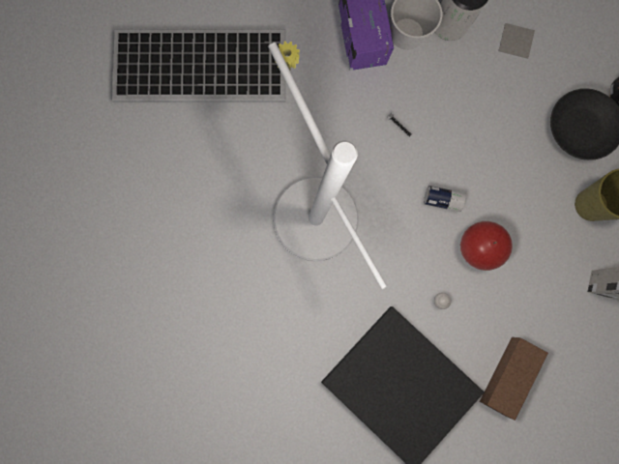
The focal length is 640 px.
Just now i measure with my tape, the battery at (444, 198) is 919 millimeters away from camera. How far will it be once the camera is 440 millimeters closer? That would be 479 millimeters.
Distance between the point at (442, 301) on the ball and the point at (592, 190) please 248 millimeters
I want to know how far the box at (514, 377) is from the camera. 885 millimeters.
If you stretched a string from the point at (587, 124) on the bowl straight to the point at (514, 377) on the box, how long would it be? It comes to 387 millimeters.
